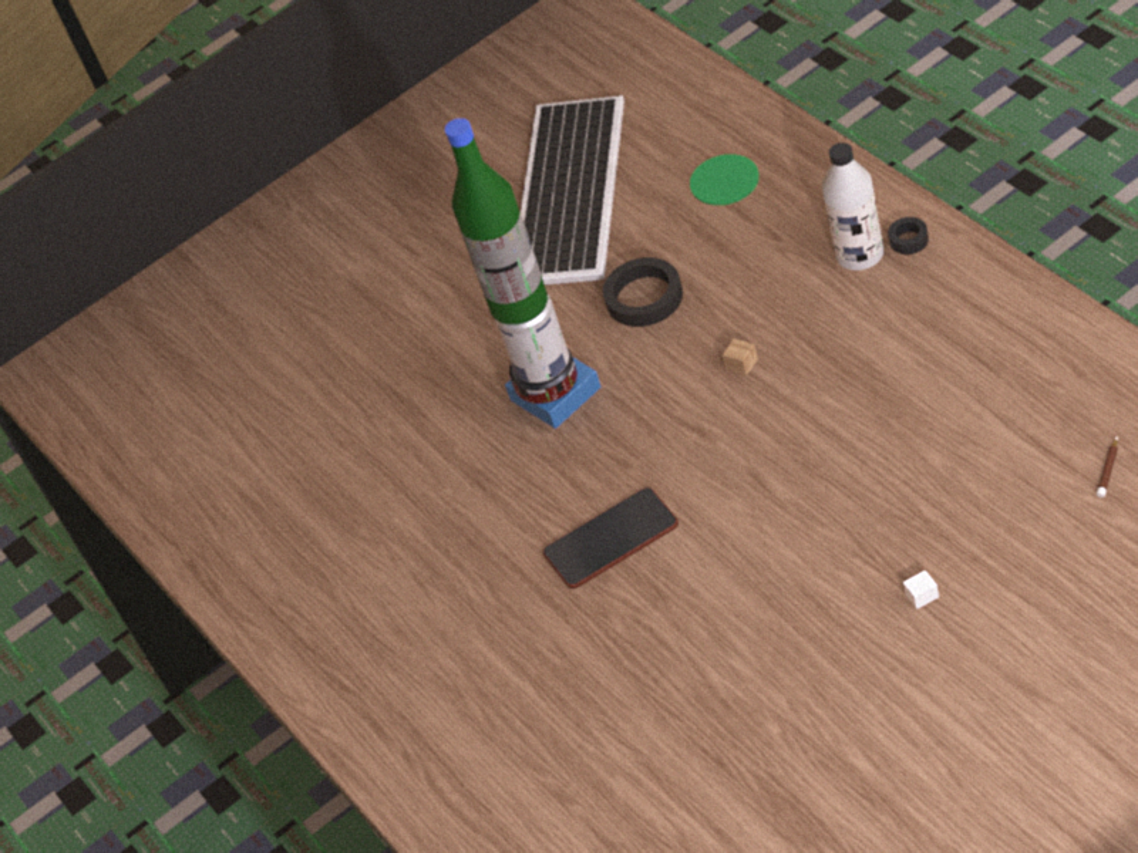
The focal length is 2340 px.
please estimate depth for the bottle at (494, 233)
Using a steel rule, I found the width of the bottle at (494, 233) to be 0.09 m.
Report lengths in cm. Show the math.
Real size ≈ 9.0 cm (given)
Opposite edges: (461, 230), (518, 211)
Size in pixels = √((518 - 461)² + (230 - 211)²) = 60 px
Distance from the camera = focal length · real size / size in pixels = 2340 · 9.0 / 60 = 351.0 cm
